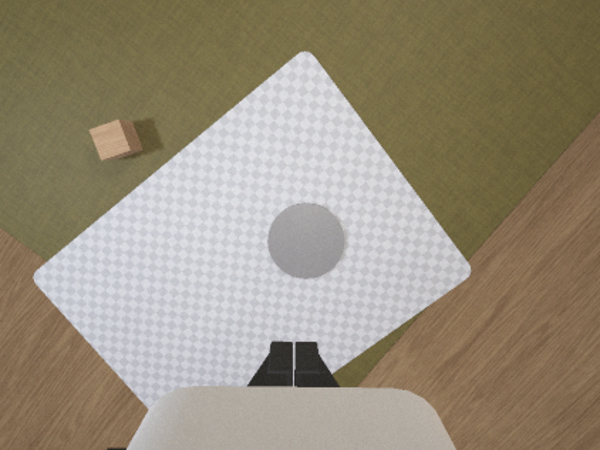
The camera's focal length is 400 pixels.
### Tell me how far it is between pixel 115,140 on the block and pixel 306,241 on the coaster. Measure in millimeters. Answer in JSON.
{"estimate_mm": 227}

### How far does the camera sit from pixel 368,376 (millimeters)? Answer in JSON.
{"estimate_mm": 1393}

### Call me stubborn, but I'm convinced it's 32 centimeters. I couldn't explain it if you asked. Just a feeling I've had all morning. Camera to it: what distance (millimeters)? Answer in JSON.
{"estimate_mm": 1393}

